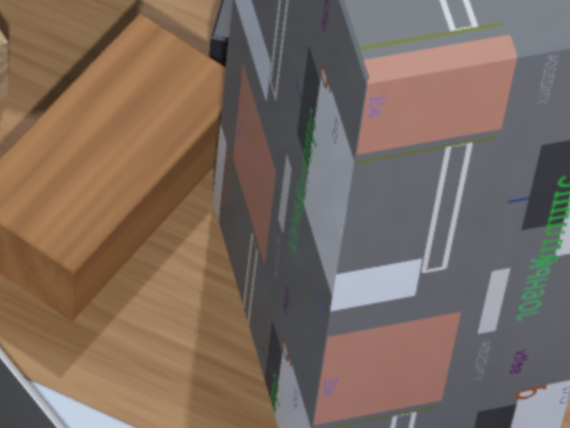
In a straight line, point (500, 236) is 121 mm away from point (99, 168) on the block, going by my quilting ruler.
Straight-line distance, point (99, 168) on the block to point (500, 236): 121 mm.
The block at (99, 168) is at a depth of 738 mm.
